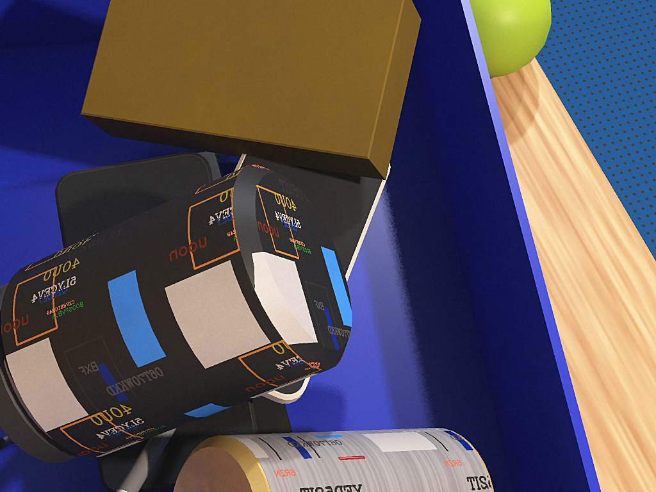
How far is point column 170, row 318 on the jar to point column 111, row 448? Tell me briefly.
Straight line: 79 mm.
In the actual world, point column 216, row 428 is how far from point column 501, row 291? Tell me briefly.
The distance is about 154 mm.
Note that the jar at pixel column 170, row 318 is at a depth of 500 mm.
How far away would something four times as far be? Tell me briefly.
Going by the figure you gave, it's 2000 mm.
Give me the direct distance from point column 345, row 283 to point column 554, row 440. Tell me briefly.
It comes to 121 mm.
